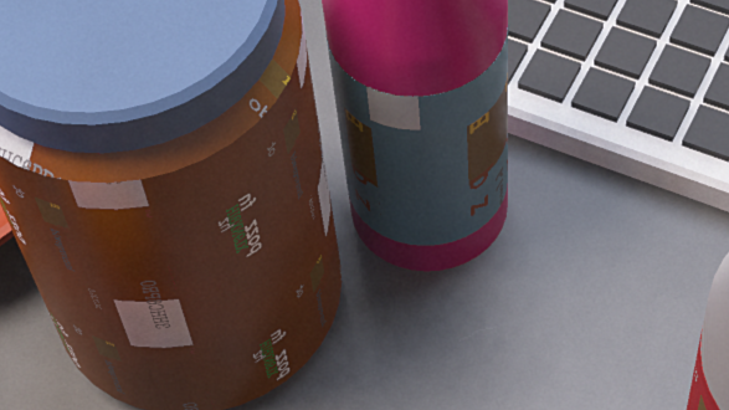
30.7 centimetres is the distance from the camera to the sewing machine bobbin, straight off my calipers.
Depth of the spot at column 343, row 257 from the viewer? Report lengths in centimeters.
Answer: 52.5 centimetres
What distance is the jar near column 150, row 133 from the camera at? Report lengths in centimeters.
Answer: 38.5 centimetres
